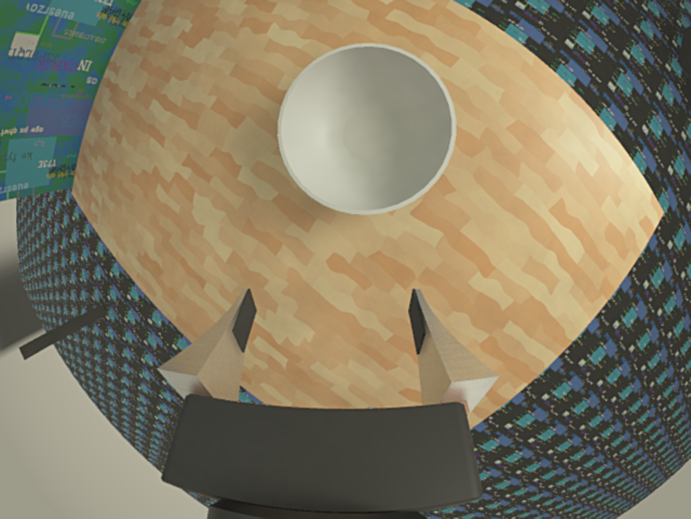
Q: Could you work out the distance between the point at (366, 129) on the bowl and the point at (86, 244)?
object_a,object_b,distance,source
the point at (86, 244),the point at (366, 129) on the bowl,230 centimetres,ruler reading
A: 230 centimetres
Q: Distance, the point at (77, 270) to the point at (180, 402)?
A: ~142.8 centimetres
